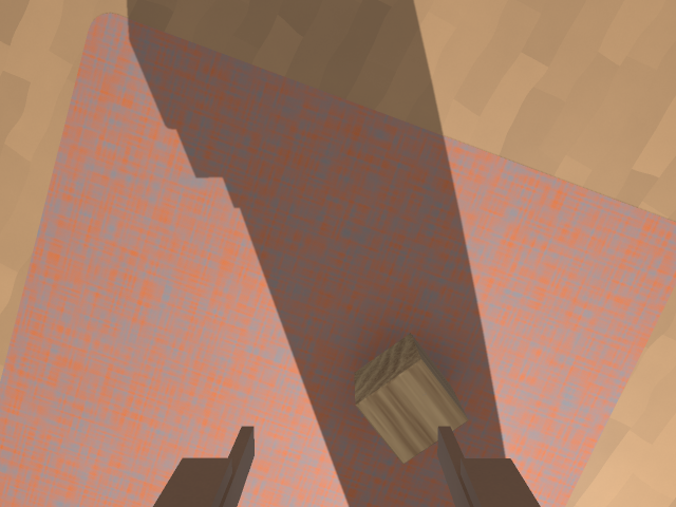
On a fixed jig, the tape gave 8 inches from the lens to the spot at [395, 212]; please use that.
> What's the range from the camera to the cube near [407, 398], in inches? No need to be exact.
7 inches
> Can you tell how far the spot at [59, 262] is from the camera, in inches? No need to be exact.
8 inches
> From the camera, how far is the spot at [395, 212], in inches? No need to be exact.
8 inches
